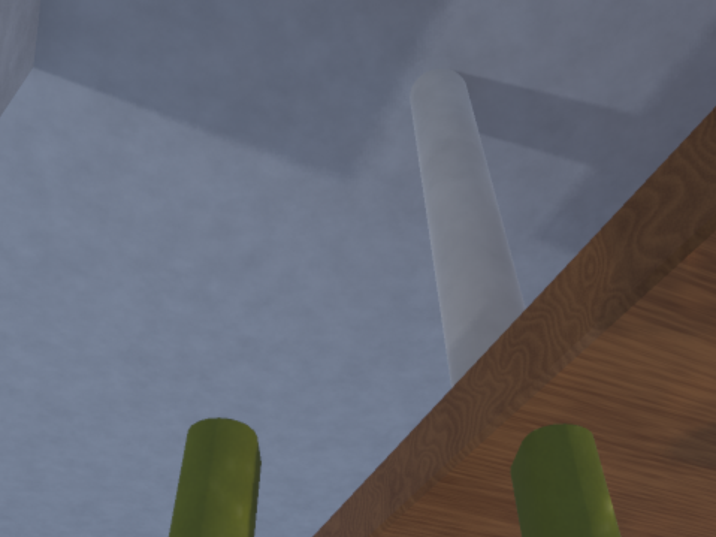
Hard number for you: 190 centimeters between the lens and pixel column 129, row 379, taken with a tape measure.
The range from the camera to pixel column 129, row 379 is 190 centimeters.
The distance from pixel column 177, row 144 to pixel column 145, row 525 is 183 centimeters.
